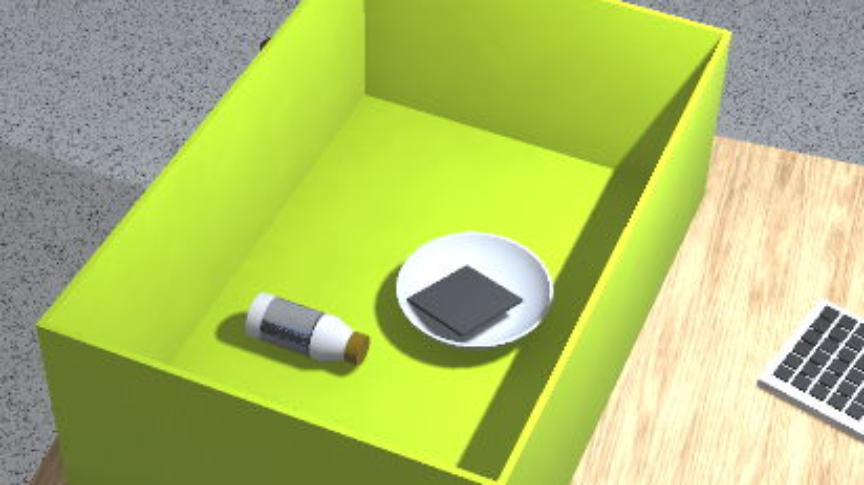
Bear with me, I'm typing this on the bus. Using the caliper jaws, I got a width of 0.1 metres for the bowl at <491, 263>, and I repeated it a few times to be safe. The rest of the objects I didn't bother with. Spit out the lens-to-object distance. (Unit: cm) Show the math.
True size = 10.0 cm (given)
Edge pixels: (397, 291), (552, 291)
Size in pixels = 552 − 397 = 155 px
Focal length ≈ 1760 px
Depth = focal length × true size / size in pixels = 1760 × 10.0 / 155 = 113.5 cm
